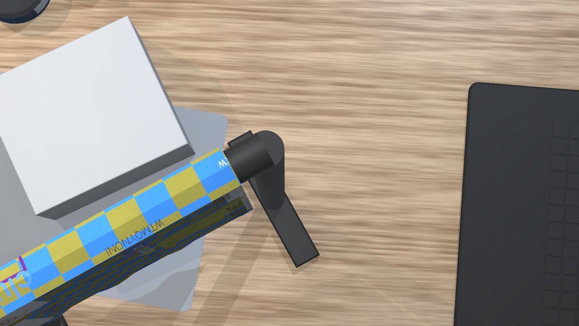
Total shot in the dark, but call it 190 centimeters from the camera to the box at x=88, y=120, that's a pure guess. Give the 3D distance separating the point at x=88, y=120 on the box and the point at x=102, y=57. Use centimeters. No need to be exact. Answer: Roughly 7 centimeters.
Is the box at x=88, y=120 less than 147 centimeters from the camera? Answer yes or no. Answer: yes
